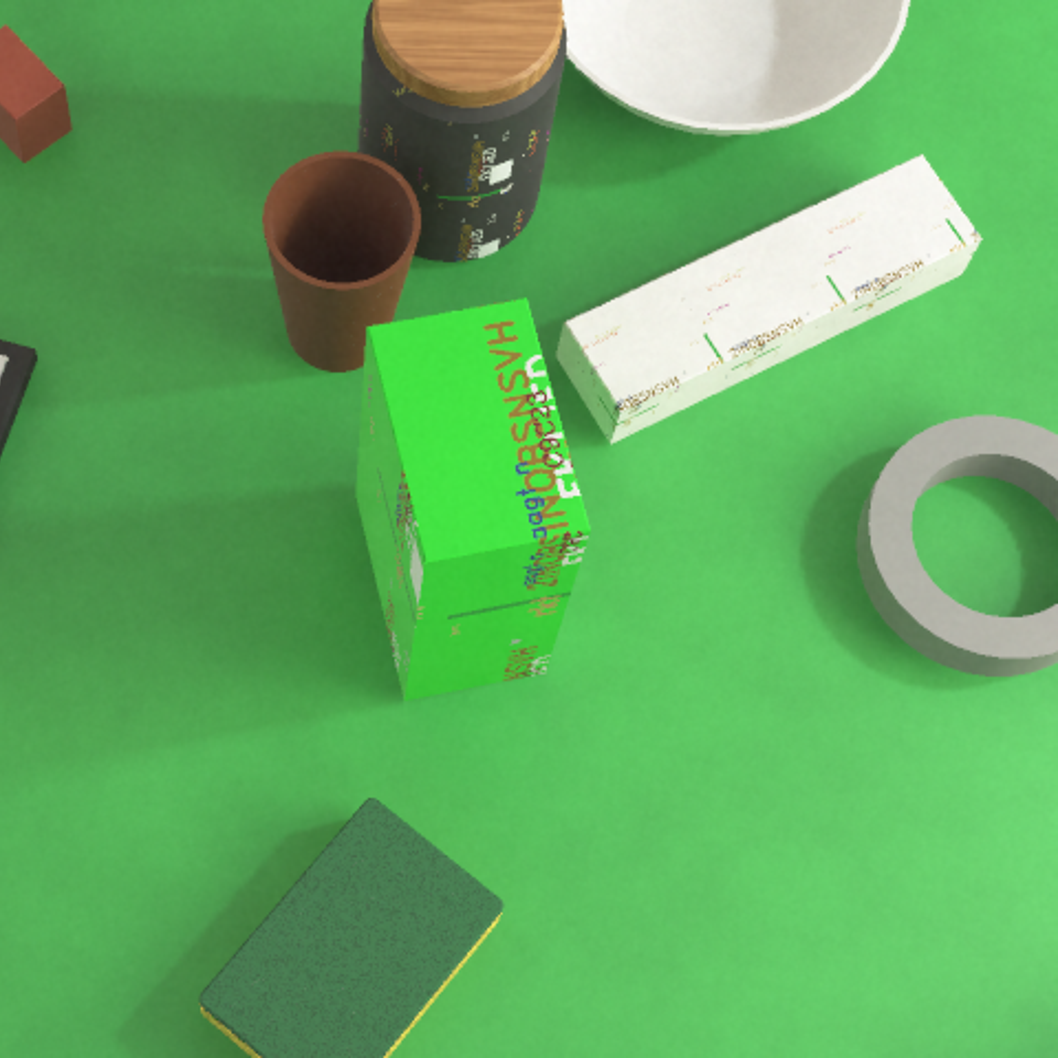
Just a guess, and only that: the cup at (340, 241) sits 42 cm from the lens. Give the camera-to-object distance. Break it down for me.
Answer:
True span ≈ 6.3 cm
Edge pixels: (265, 237), (404, 281)
Span in the image = √((404 − 265)² + (281 − 237)²) = 146 px
Focal length ≈ 2290 px
Distance from the camera = focal length × true span / span in the image = 2290 × 6.3 / 146 = 98.8 cm
